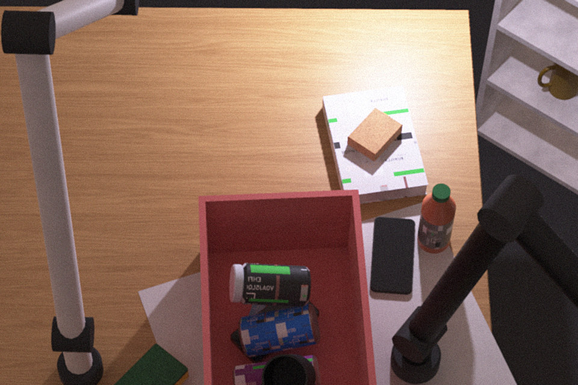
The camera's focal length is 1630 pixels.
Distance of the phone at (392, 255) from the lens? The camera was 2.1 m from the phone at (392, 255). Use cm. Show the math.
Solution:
Distance ≈ 210.0 cm (your figure)
Answer: 210.0 cm
